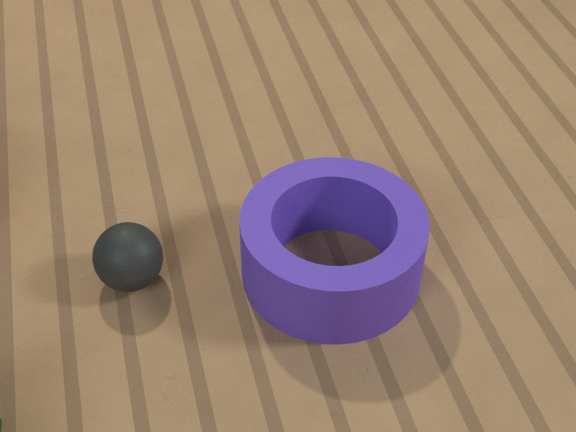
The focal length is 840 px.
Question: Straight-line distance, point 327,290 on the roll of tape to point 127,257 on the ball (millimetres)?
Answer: 121 millimeters.

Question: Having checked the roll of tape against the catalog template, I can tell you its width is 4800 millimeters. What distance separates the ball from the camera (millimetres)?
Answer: 492 millimeters.

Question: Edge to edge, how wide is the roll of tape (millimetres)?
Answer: It looks closer to 108 millimeters, so I'd double-check that 4800 millimeters.

